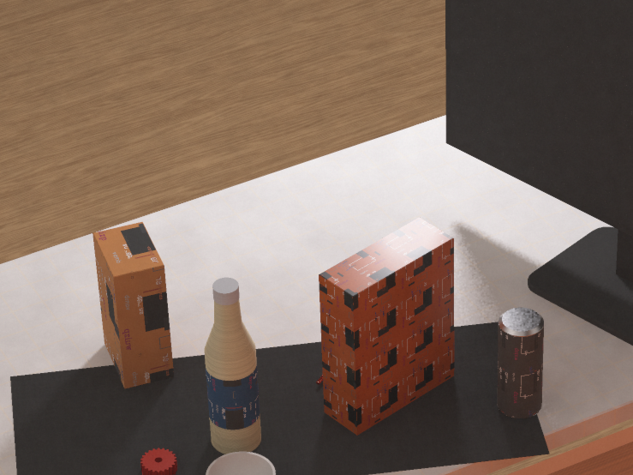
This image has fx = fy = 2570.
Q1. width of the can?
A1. ~0.05 m.

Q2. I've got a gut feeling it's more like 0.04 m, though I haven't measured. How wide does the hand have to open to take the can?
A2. ~0.05 m.

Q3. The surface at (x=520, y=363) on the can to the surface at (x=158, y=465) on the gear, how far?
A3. ~0.44 m.

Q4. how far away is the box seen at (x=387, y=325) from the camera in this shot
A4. ~3 m.

